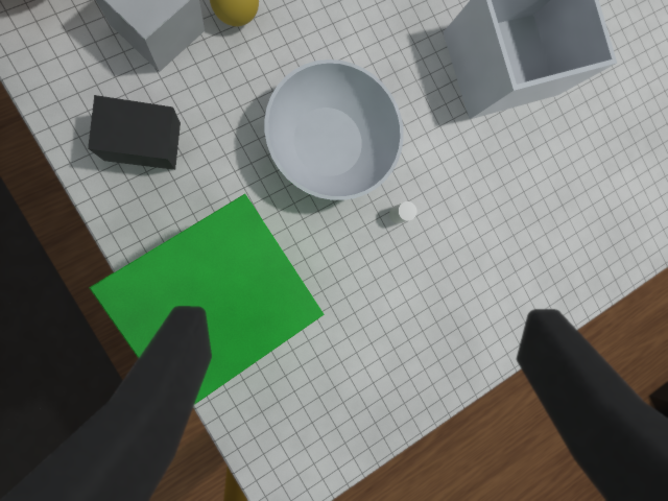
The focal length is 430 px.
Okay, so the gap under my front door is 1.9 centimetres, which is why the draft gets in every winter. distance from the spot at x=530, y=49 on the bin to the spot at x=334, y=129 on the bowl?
21.9 centimetres

